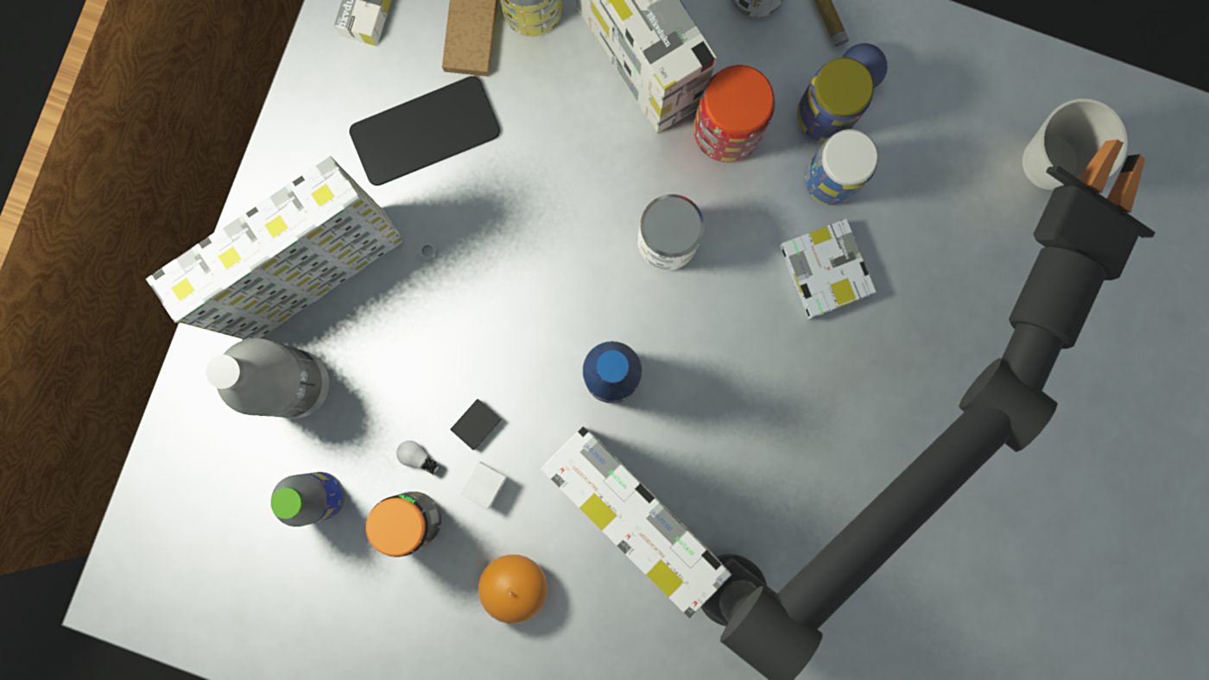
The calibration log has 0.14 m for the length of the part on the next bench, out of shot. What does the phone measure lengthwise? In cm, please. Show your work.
Depth ≈ 159.6 cm
Opposite edges: (358, 157), (489, 104)
Size in pixels = sqrt((489 - 358)^2 + (157 - 104)^2) = 141 px
Focal length ≈ 1440 px
Real size = depth * size in pixels / focal length = 159.6 * 141 / 1440 = 15.6 cm
